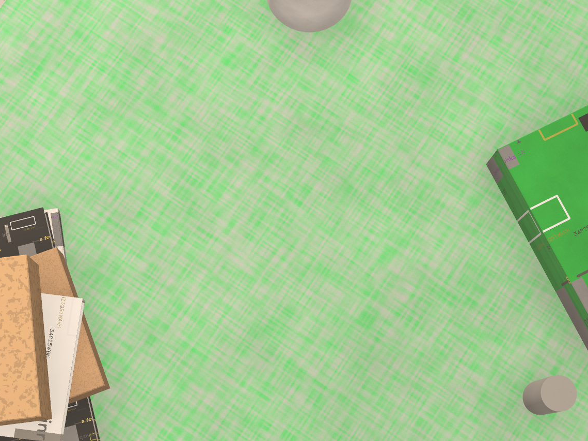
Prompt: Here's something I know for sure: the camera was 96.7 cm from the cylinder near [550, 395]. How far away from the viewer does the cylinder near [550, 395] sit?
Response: 96.7 cm

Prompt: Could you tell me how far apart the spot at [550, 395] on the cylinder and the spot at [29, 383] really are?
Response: 41.7 cm

